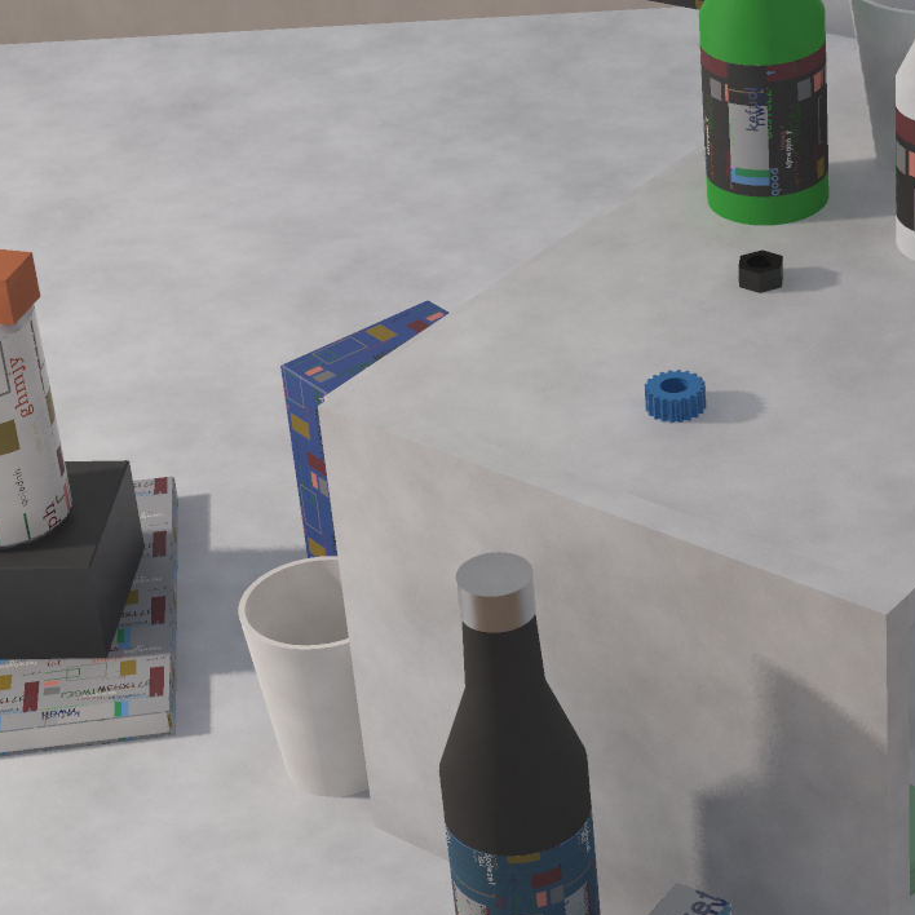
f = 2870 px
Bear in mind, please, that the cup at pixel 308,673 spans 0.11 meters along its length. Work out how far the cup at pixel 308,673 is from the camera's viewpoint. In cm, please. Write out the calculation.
Real size ≈ 11.0 cm (your figure)
Opposite edges: (285, 565), (316, 794)
Size in the image = √((316 - 285)² + (794 - 565)²) = 231 px
Depth = focal length · real size / size in the image = 2870 · 11.0 / 231 = 136.7 cm
